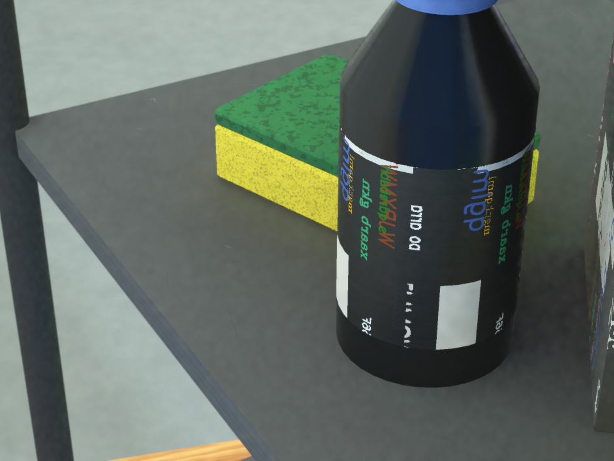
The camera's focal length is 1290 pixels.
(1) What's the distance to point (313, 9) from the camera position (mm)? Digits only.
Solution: 3029
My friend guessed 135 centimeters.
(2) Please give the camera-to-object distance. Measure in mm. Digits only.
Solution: 3029
